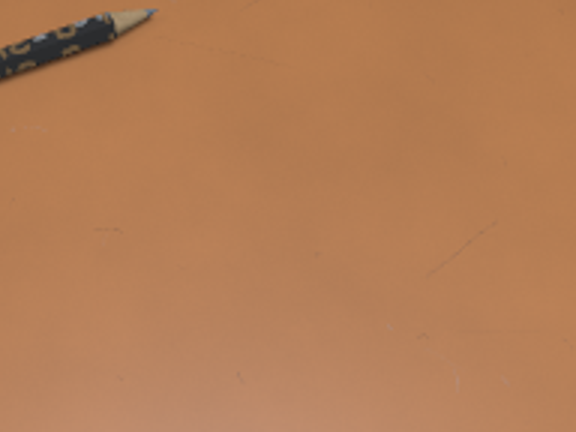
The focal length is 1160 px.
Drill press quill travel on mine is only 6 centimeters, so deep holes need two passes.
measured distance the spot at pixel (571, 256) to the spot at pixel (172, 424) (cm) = 10
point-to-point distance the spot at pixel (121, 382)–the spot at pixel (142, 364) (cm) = 0.6
